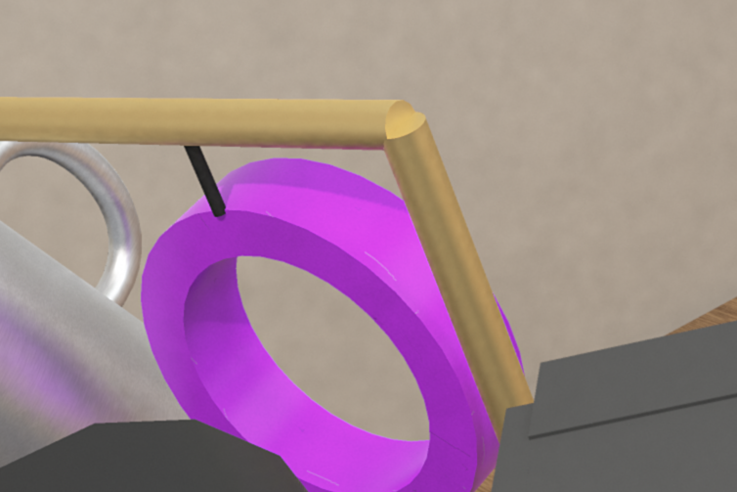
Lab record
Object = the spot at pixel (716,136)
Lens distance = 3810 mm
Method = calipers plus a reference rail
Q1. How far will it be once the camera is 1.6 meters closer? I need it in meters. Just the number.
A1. 2.21

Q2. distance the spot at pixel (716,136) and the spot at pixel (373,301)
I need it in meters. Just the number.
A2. 3.06

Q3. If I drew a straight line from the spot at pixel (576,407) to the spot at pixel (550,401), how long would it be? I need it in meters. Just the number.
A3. 0.005

